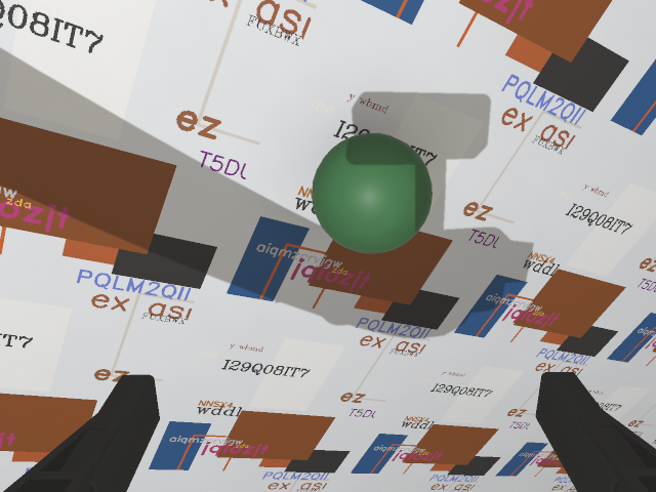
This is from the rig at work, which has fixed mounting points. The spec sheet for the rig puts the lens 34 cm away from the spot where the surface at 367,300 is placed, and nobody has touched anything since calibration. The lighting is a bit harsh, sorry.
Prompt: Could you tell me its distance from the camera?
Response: 34 cm

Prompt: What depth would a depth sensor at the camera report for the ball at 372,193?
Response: Around 22.8 cm

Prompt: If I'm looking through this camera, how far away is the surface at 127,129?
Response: Around 23.7 cm

